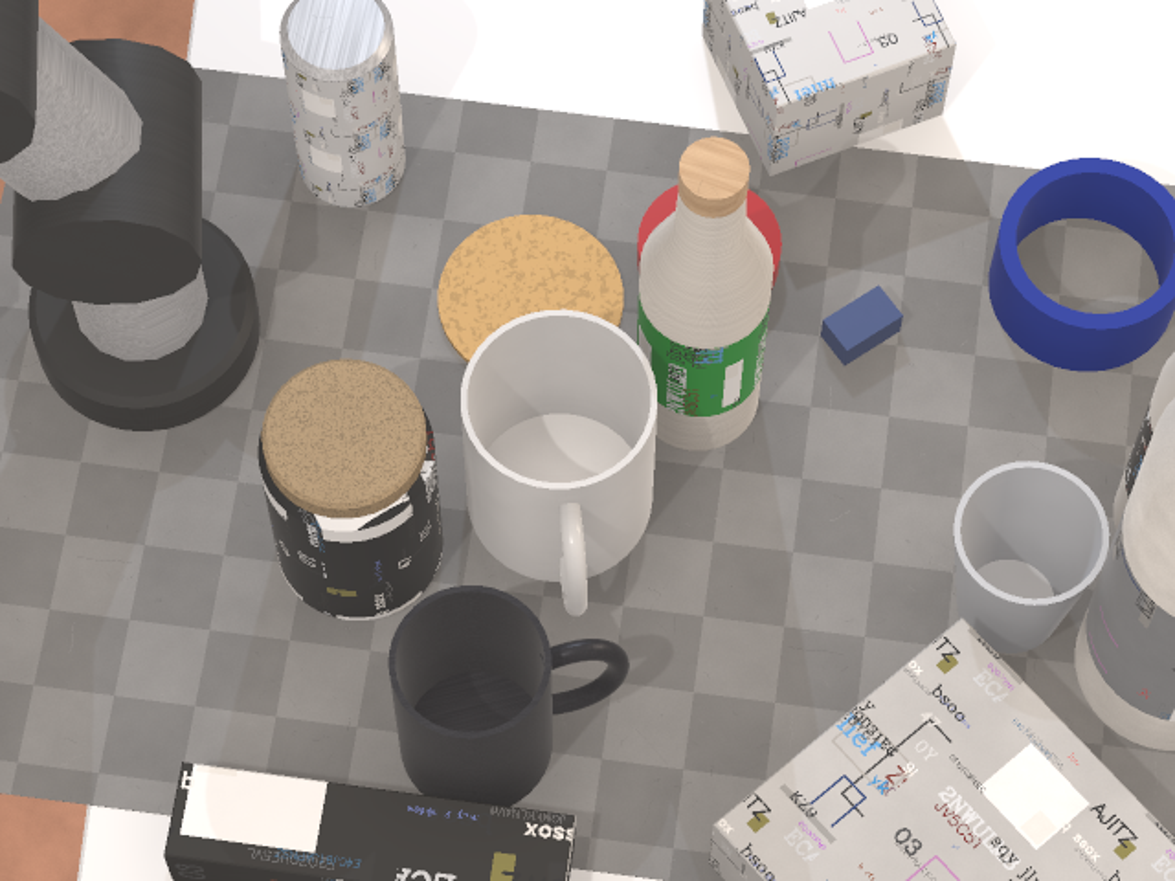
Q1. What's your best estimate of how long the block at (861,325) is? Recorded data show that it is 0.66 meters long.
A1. Roughly 0.04 meters. The 0.66 meters figure must have the wrong number or unit.

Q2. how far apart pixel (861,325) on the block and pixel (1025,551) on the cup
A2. 0.14 meters

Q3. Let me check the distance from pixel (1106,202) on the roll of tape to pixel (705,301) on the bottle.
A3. 0.27 meters

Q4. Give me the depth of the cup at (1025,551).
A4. 1.65 meters

